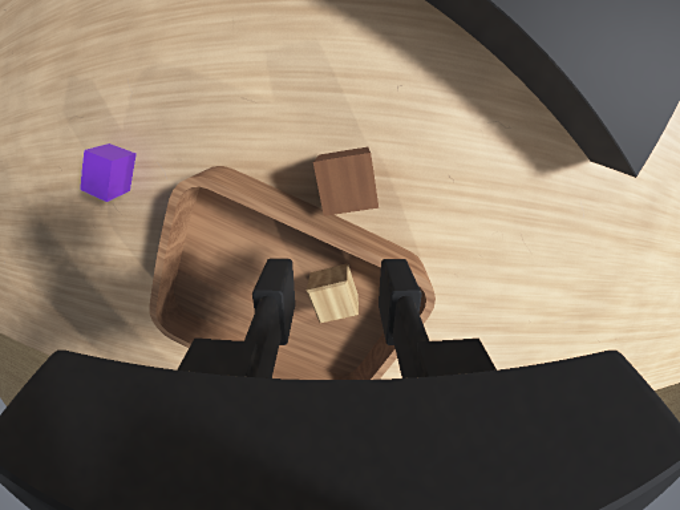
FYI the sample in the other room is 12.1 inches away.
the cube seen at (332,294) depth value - 6.7 inches
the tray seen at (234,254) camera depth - 7.5 inches
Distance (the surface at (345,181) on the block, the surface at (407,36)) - 3.3 inches
